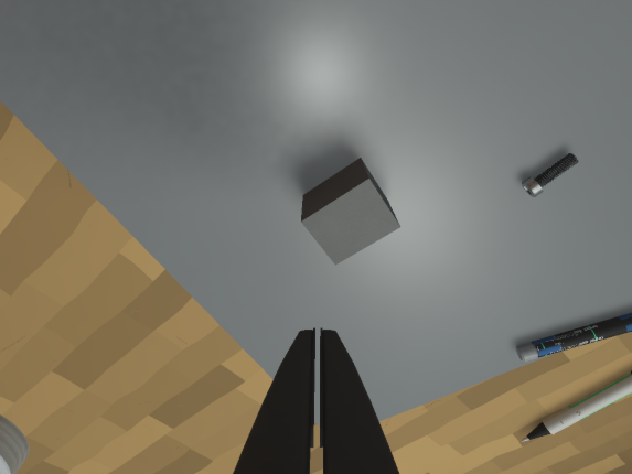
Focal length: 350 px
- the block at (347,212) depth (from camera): 142 mm.
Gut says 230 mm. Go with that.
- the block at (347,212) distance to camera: 142 mm.
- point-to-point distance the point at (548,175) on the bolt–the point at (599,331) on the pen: 113 mm.
